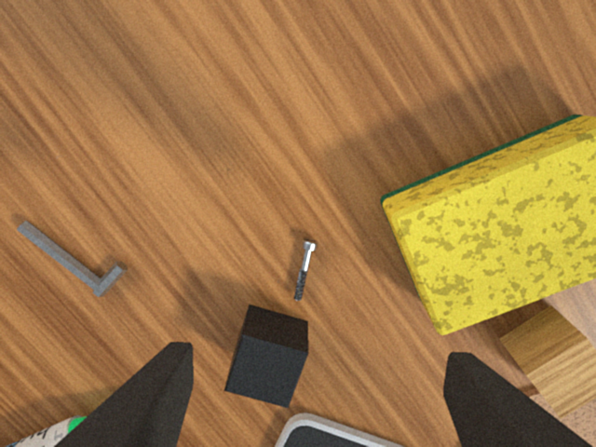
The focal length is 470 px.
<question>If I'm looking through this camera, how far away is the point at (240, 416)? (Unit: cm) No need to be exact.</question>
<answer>24</answer>
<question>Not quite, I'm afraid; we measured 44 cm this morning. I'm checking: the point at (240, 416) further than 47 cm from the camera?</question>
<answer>no</answer>
